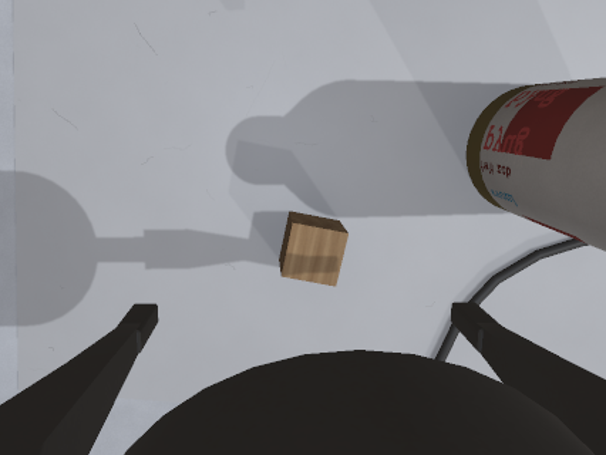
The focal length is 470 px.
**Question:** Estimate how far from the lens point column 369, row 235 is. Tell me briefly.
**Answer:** I'd say 241 mm.

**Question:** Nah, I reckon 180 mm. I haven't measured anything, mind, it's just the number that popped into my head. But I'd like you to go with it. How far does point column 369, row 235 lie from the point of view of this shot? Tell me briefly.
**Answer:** I'd estimate 241 mm.

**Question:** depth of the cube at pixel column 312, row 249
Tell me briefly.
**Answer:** Somewhere near 214 mm.

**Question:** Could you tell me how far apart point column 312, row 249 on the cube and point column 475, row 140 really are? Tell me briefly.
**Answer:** I get 92 mm.

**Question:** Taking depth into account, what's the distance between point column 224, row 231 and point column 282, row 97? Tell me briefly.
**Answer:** About 71 mm, straight-line.

